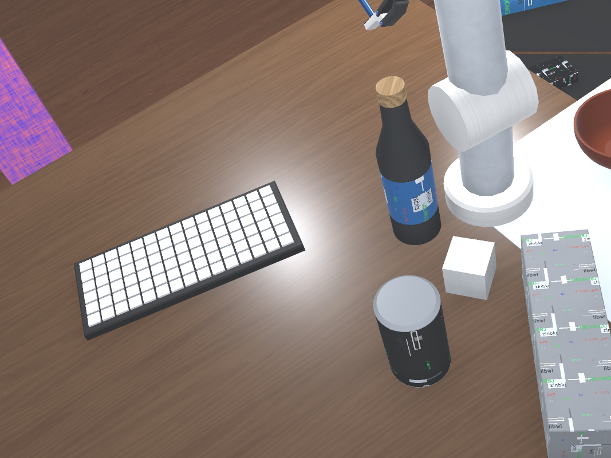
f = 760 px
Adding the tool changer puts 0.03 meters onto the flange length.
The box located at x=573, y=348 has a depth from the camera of 0.73 meters.
